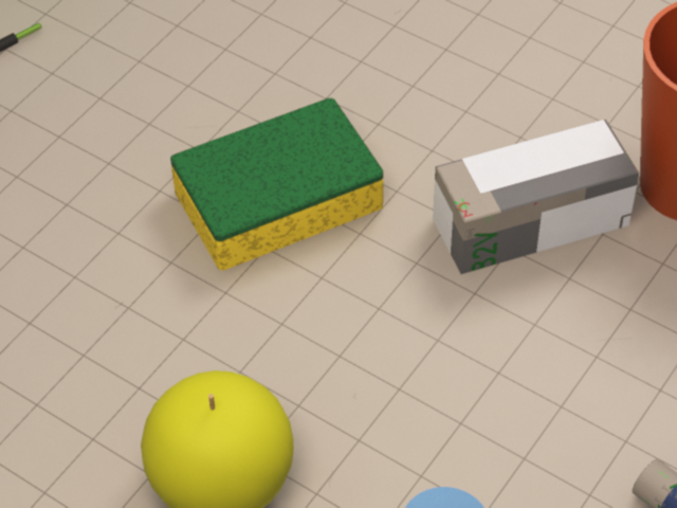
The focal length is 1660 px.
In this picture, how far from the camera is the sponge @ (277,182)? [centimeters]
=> about 90.5 centimeters
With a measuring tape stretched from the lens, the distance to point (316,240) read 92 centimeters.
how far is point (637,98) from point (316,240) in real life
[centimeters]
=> about 21.7 centimeters
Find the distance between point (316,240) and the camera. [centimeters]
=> 92 centimeters
